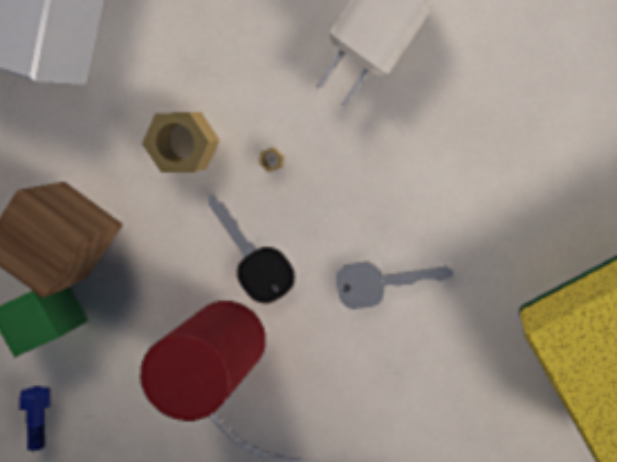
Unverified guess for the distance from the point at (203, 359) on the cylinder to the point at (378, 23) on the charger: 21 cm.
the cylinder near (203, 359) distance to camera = 28 cm
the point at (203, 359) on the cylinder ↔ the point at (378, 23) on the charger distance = 15 cm
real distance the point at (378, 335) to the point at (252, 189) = 9 cm
